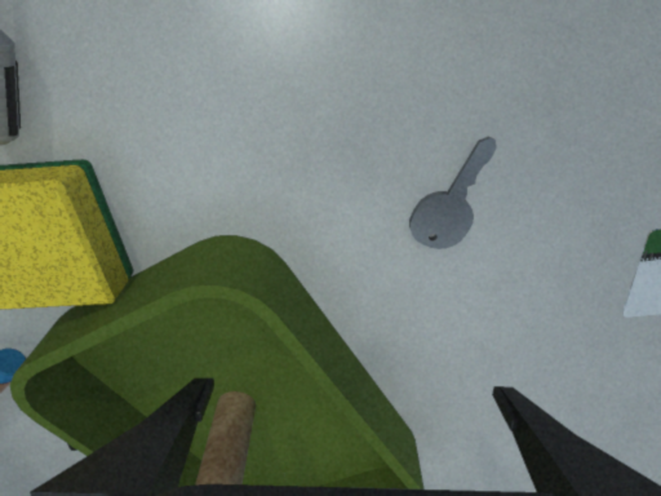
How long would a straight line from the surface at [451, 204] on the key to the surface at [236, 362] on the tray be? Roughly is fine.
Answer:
6 inches.
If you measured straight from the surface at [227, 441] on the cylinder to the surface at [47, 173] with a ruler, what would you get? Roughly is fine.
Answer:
6 inches.
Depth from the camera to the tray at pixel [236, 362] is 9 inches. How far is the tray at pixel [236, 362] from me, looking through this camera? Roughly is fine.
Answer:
9 inches.
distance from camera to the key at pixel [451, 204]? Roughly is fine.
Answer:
7 inches.
